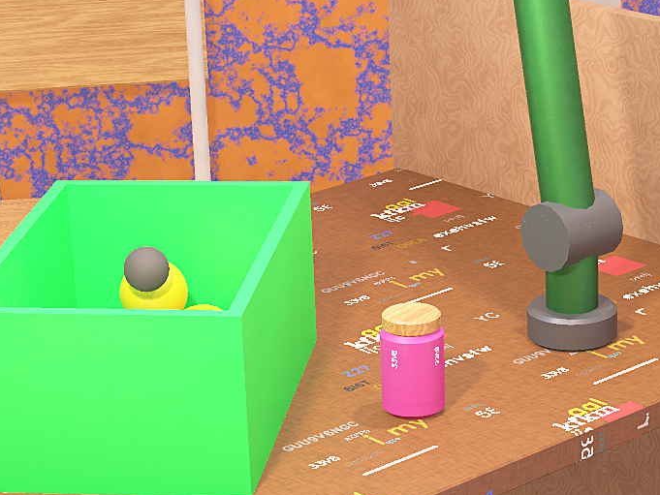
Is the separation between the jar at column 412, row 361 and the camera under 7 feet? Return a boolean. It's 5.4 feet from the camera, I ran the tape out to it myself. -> true
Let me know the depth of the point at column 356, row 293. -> about 6.3 feet
